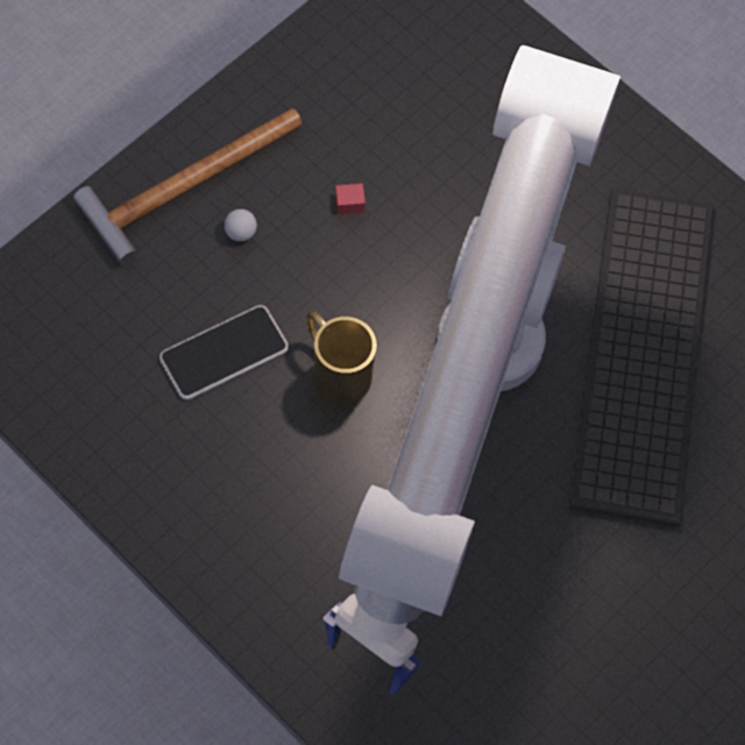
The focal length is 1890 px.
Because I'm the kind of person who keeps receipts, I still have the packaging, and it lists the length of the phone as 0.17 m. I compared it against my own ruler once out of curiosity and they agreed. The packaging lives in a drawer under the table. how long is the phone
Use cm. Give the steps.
Real size = 17.0 cm (given)
There's nothing to calculate: the length is 17.0 cm.
